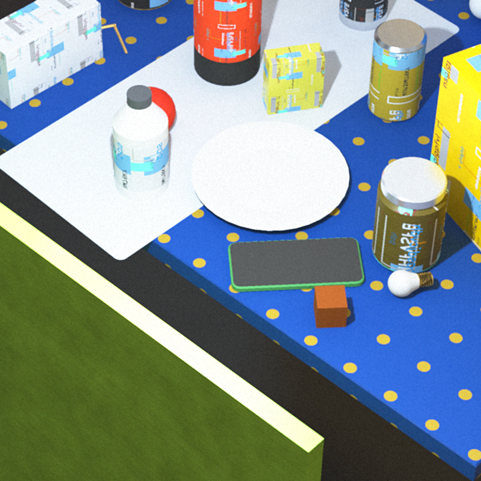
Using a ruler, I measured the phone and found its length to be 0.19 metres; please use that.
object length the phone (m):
0.19
